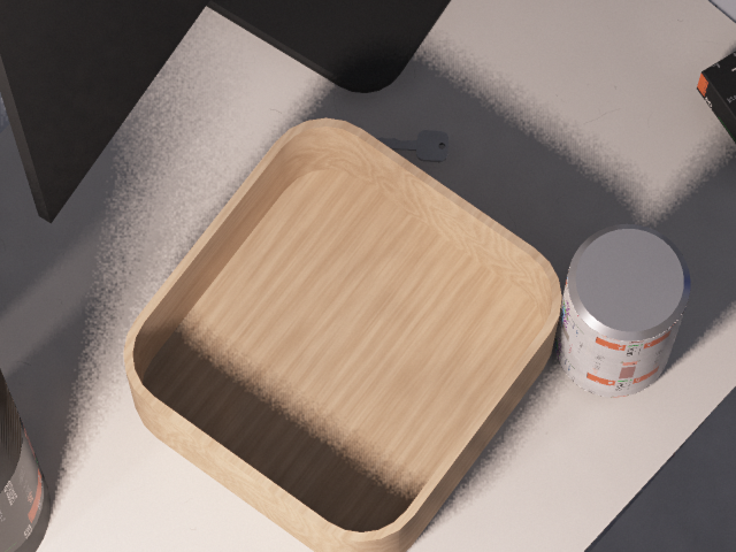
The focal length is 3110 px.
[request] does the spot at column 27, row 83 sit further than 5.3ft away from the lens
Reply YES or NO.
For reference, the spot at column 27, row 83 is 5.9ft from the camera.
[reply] YES
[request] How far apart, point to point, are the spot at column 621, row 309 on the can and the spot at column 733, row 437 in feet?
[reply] The 3D distance between the spot at column 621, row 309 on the can and the spot at column 733, row 437 comes to 3.6ft.
